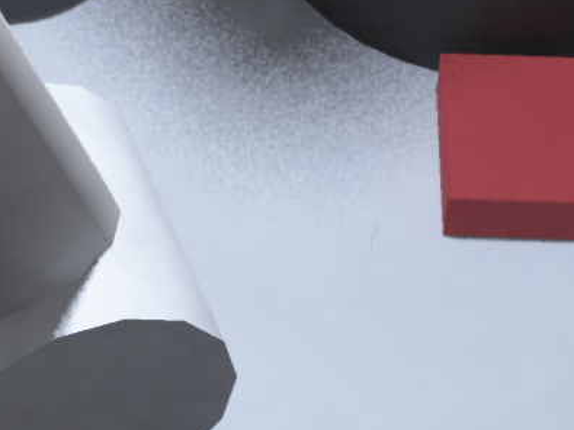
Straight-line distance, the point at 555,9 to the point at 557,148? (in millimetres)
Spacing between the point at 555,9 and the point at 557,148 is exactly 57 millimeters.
57
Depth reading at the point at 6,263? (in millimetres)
620
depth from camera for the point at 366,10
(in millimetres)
960
